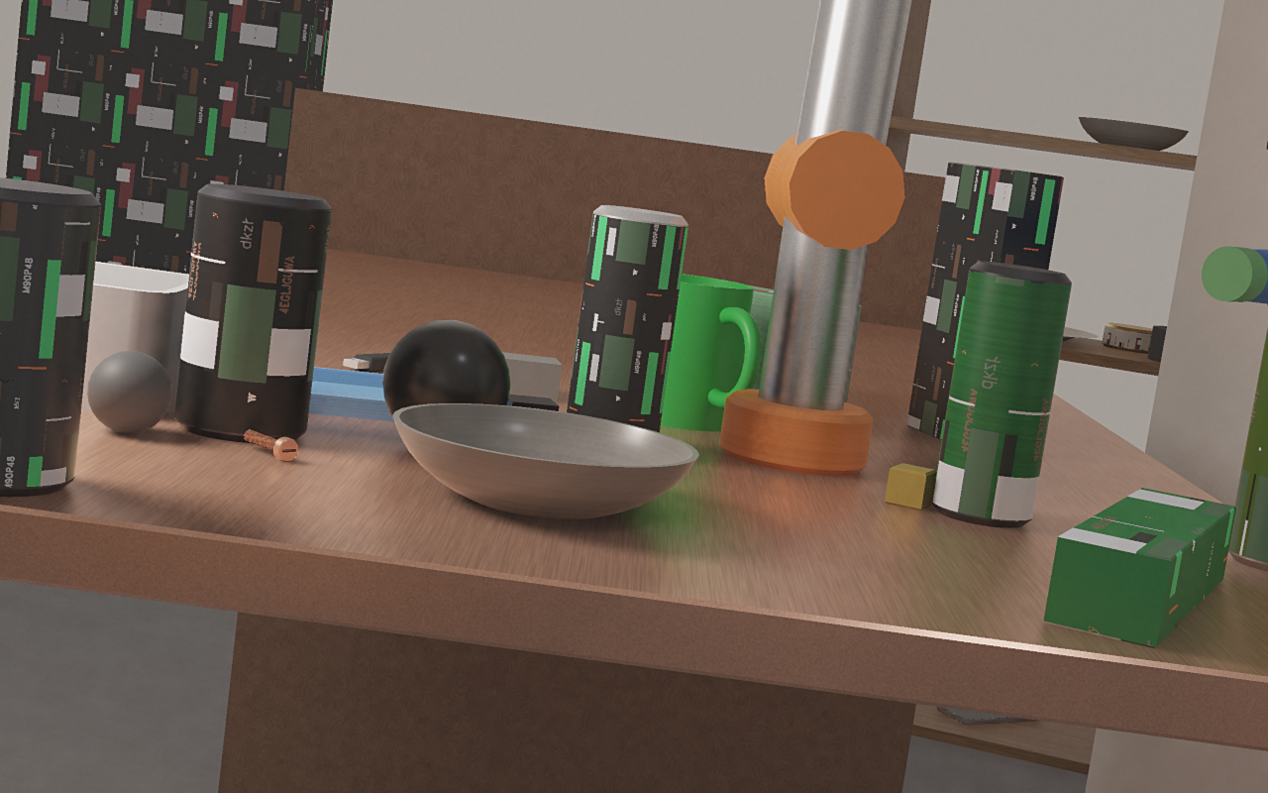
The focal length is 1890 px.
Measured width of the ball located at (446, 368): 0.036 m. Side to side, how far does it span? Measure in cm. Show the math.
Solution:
Actual size = 3.6 cm, as given
There's nothing to calculate: the width is 3.6 cm.
